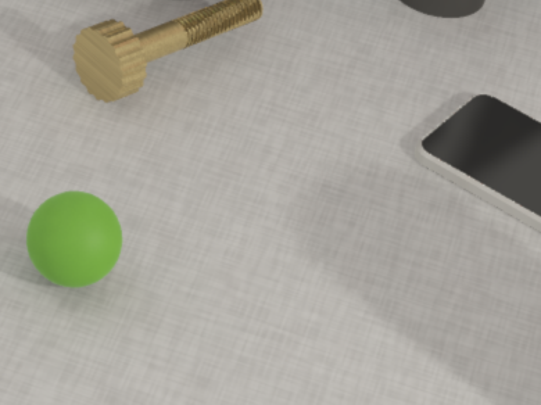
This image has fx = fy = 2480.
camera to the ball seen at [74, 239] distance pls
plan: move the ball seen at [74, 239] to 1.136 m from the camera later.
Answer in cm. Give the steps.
Real size ≈ 4.1 cm
Edges: (27, 239), (121, 239)
Size in pixels = 121 − 27 = 94 px
Distance from the camera = focal length × real size / size in pixels = 2480 × 4.1 / 94 = 108.2 cm
